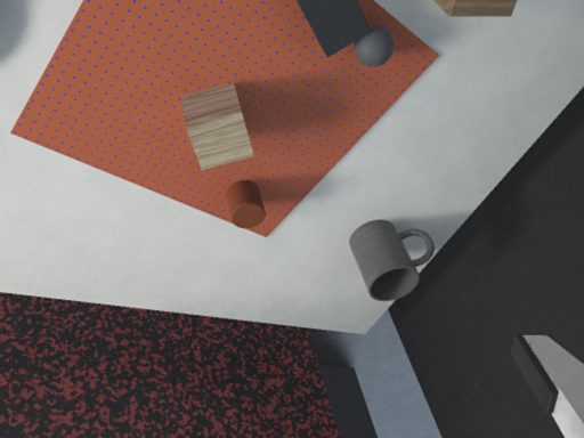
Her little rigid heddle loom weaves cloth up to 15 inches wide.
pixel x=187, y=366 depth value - 38 inches
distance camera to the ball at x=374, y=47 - 21 inches
